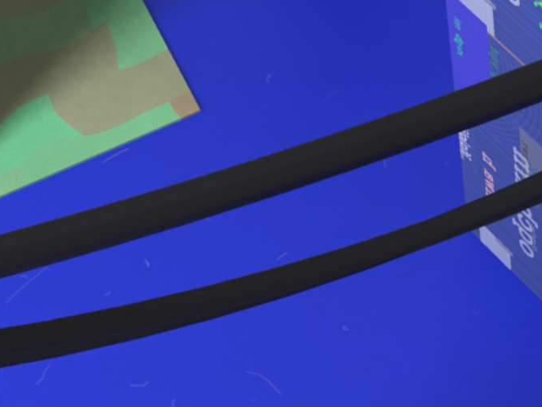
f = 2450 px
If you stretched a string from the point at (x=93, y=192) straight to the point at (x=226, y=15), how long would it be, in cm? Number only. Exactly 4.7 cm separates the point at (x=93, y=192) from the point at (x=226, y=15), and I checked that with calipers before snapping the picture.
4.7
